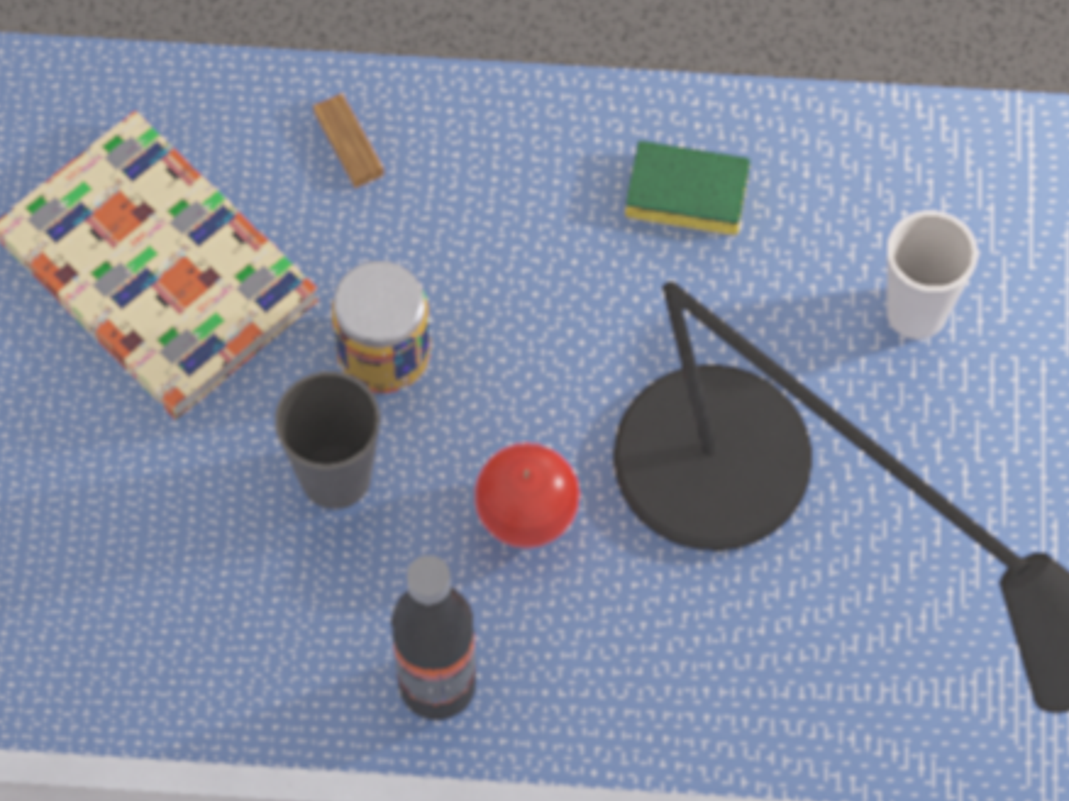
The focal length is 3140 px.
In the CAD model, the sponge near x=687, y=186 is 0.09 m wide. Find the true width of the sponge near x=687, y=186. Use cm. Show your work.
True size = 9.0 cm (given)
So the width is 9.0 cm.
